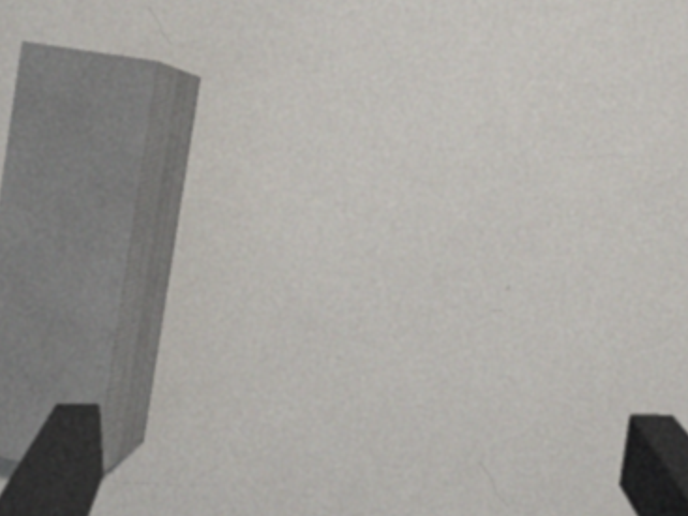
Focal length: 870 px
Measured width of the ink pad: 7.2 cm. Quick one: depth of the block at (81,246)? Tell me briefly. In camera coordinates, the block at (81,246) has a depth of 23.6 cm.
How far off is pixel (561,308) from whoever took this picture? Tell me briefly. The camera is separated from pixel (561,308) by 25.2 cm.
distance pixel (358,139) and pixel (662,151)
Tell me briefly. Straight-line distance, pixel (358,139) to pixel (662,151): 8.5 cm.
